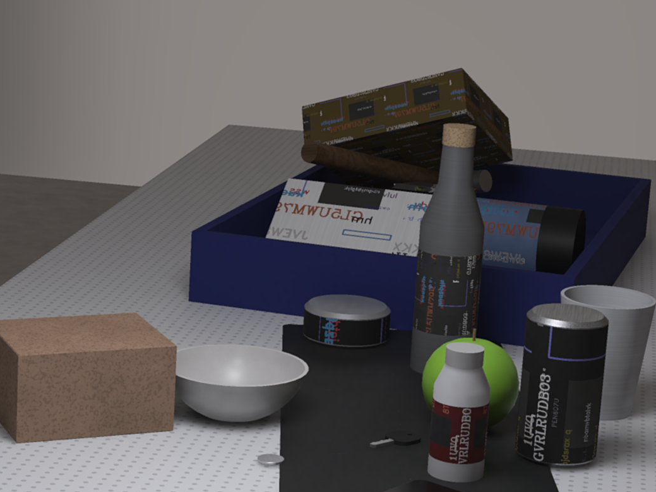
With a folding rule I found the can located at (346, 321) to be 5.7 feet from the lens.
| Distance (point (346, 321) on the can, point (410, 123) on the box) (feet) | 1.3 |
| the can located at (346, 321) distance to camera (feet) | 5.7 |
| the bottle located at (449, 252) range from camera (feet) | 5.4 |
